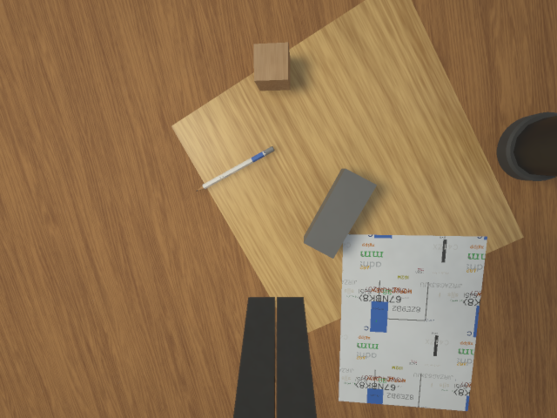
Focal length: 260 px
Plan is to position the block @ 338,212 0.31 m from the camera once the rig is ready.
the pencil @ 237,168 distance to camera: 0.4 m
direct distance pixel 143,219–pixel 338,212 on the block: 0.32 m
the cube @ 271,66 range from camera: 0.34 m
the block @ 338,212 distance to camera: 0.37 m
